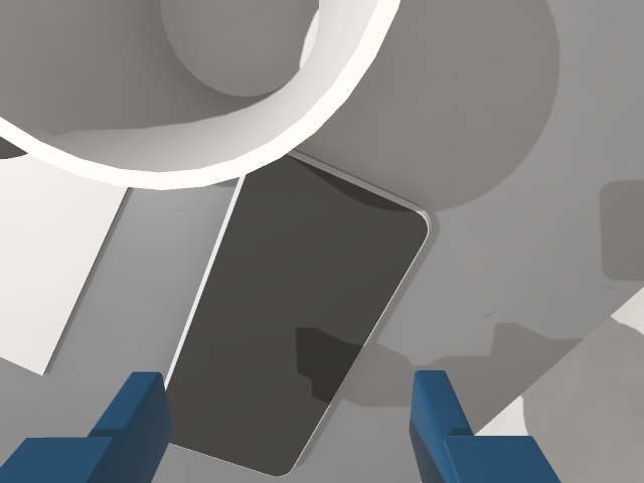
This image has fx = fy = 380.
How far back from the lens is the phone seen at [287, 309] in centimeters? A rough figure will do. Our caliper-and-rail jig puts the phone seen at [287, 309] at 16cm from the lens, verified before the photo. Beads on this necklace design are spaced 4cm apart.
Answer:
16cm
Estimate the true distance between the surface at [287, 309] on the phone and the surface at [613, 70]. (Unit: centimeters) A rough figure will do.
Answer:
15cm
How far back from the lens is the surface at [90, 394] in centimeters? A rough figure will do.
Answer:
19cm
